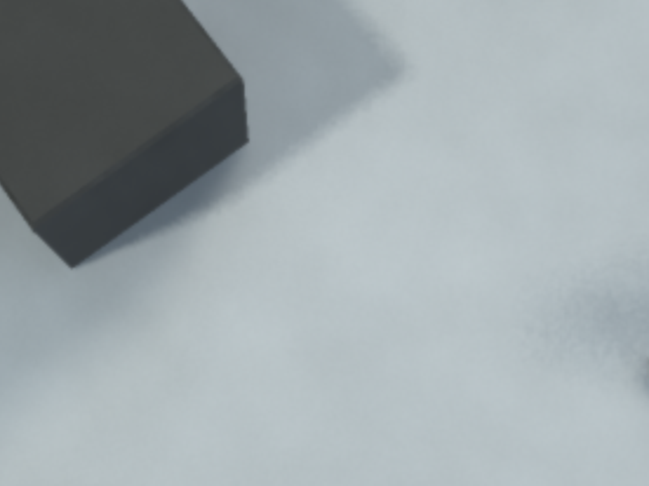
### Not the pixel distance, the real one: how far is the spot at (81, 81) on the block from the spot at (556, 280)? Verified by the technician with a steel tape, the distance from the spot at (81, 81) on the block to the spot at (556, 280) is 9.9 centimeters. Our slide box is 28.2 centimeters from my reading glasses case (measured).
9.9 centimeters

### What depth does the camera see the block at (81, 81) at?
20.9 centimeters

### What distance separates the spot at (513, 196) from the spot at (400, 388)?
4.3 centimeters

